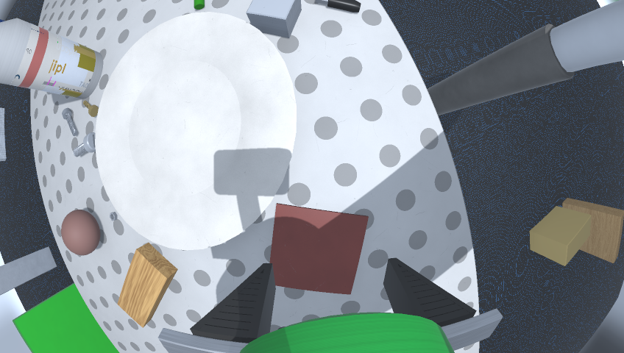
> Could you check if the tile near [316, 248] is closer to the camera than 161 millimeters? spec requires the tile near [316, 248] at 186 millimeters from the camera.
no
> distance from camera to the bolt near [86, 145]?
178 millimeters
